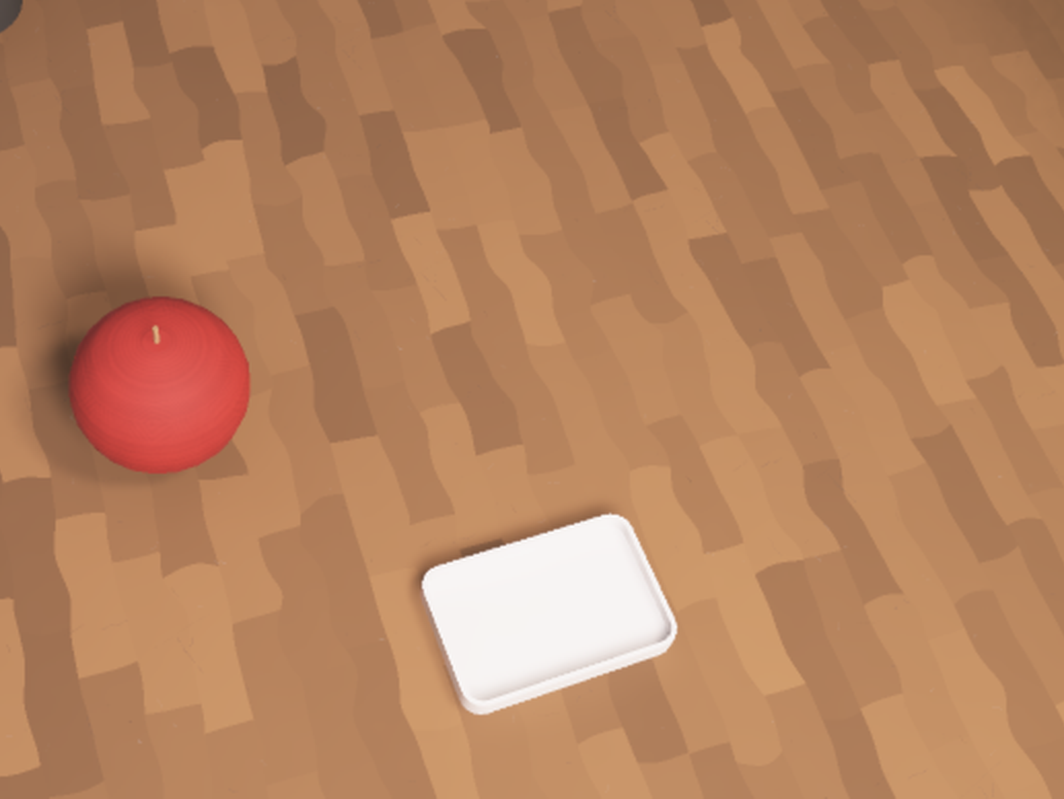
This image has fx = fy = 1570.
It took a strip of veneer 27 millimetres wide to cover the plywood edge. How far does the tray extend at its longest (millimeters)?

around 103 millimetres

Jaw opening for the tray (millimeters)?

around 71 millimetres

